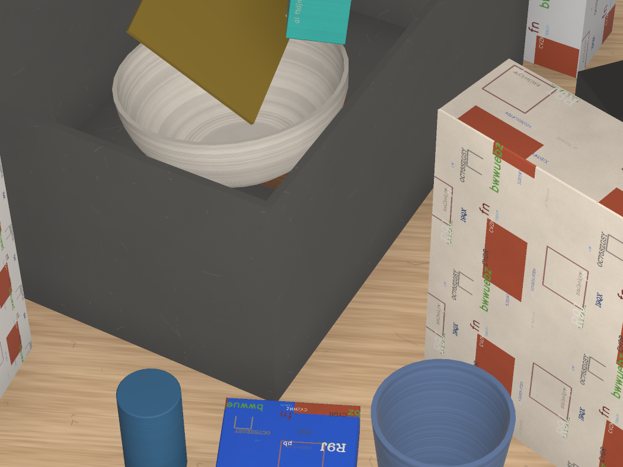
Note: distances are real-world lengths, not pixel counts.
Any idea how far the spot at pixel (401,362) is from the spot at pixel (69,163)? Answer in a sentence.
The segment joining the spot at pixel (401,362) and the spot at pixel (69,163) has a length of 0.251 m.
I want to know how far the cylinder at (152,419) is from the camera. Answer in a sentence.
The range from the camera to the cylinder at (152,419) is 1.057 m.
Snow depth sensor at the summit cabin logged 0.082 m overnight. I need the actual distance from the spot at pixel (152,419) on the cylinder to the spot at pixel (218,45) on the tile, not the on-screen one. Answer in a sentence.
A string stretched from the spot at pixel (152,419) on the cylinder to the spot at pixel (218,45) on the tile would measure 0.274 m.
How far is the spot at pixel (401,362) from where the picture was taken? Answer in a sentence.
In camera coordinates, the spot at pixel (401,362) has a depth of 1.172 m.
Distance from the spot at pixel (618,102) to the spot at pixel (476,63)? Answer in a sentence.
Measured in 3D, the distance from the spot at pixel (476,63) to the spot at pixel (618,102) is 0.102 m.
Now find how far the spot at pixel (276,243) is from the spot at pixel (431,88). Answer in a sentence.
A straight line from the spot at pixel (431,88) to the spot at pixel (276,243) would be 0.211 m long.
